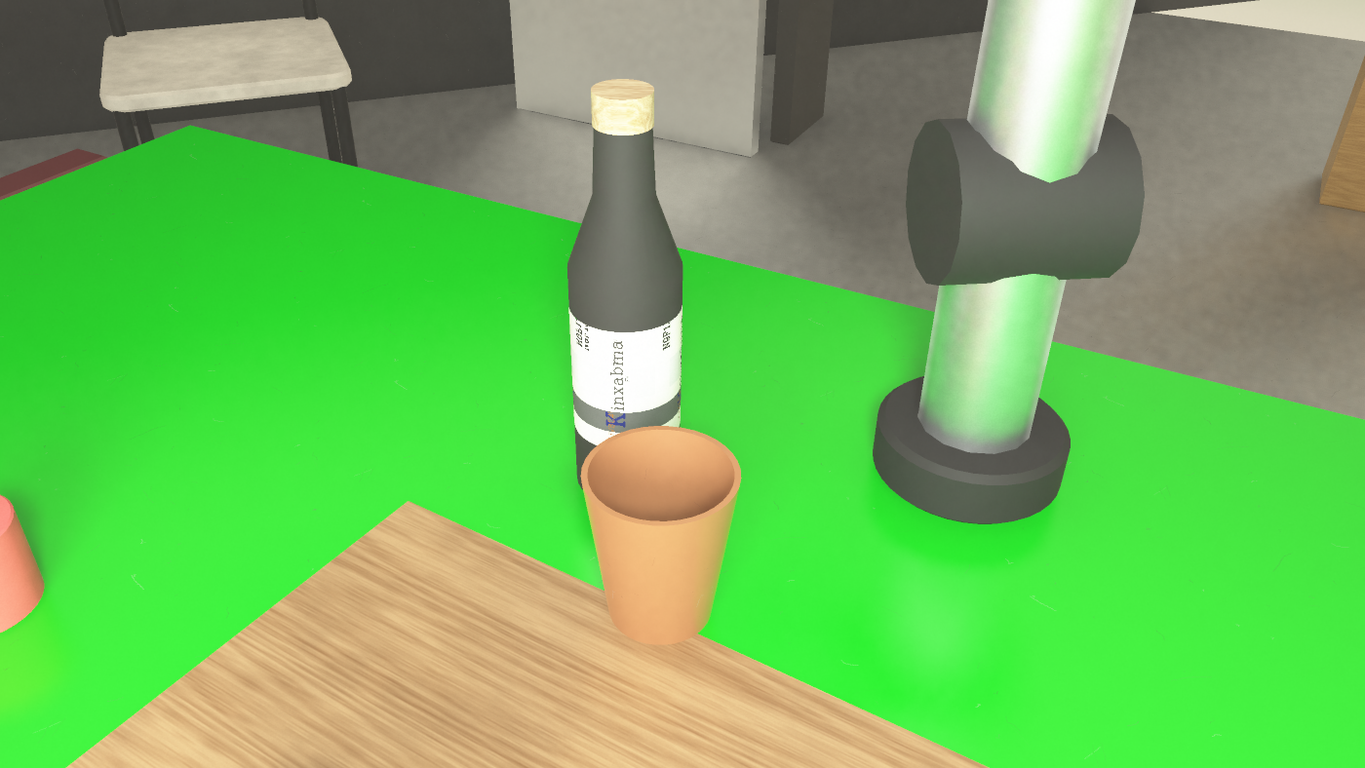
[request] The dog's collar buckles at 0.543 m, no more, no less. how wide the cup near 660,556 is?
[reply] Close to 0.064 m.
